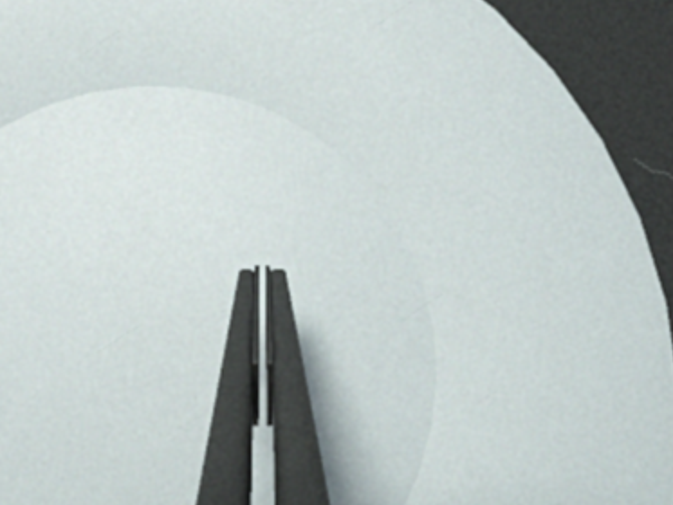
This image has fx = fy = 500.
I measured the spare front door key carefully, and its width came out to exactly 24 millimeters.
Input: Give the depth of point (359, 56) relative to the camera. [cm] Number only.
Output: 12.2
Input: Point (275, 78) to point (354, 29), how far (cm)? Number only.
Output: 2.2
